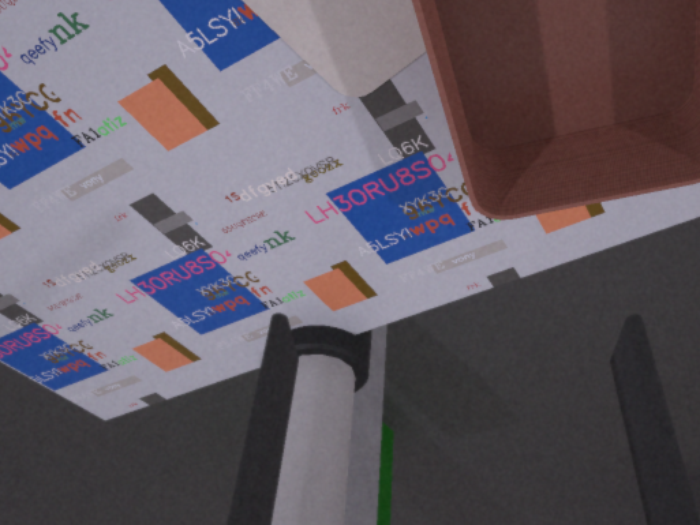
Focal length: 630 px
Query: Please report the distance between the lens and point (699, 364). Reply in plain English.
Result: Around 193.3 centimetres.
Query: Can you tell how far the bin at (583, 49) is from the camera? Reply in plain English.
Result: Around 34.9 centimetres.
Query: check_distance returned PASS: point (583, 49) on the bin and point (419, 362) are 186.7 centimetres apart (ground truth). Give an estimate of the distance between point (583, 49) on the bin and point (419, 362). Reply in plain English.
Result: Based on your figure, 186.7 centimetres.
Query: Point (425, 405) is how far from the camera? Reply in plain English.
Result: The camera is 238.3 centimetres from point (425, 405).
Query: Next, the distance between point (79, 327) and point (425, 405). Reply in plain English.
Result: It comes to 188.7 centimetres.
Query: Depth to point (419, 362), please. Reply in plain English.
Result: It's 217.7 centimetres away.
